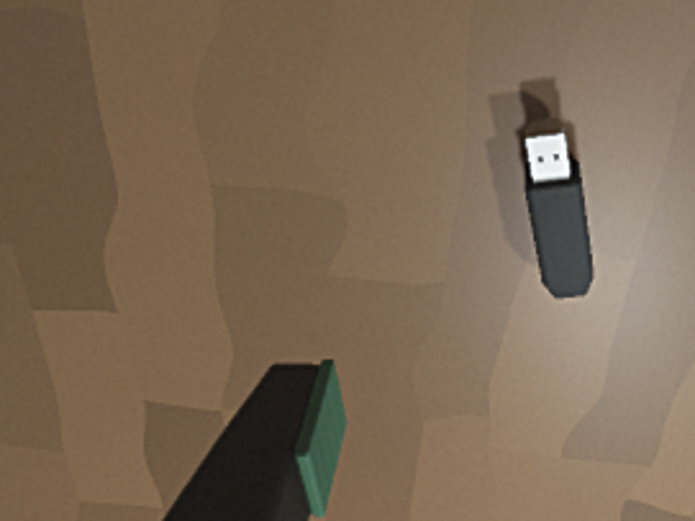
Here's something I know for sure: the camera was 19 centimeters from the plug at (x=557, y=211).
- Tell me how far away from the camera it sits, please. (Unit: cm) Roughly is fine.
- 19 centimeters
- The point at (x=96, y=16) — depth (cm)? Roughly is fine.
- 19 centimeters
